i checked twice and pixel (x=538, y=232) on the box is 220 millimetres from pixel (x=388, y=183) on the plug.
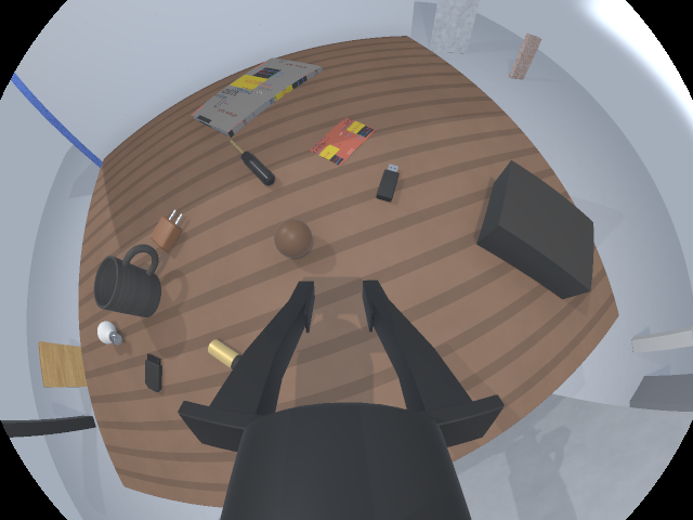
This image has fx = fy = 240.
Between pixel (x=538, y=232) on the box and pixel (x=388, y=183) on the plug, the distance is 220 millimetres.
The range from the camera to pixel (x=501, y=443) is 424 millimetres.
